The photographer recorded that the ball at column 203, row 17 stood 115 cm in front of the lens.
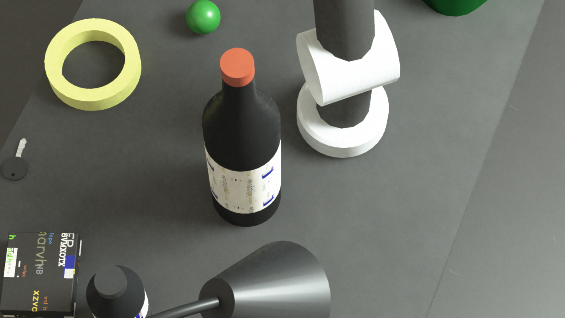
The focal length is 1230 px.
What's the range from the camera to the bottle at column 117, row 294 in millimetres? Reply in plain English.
The depth is 965 mm.
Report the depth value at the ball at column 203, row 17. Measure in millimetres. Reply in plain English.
It's 1150 mm, as stated.
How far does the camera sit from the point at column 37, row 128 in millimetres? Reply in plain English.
It's 1136 mm away.
